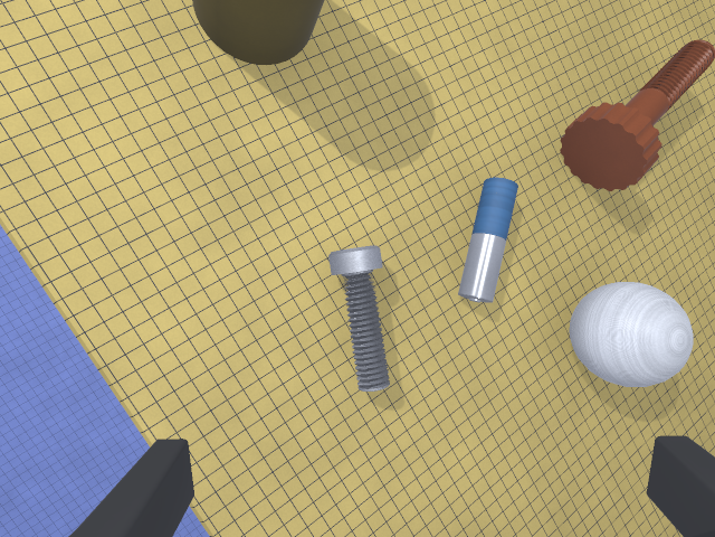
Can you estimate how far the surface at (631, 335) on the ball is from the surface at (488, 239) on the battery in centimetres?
8.2
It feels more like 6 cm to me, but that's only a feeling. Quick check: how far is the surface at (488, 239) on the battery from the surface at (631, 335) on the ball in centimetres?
8.2
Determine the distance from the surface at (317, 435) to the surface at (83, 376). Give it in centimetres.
94.3
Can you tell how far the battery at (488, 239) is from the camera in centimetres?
22.1
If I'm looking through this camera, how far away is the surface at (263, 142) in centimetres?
20.3
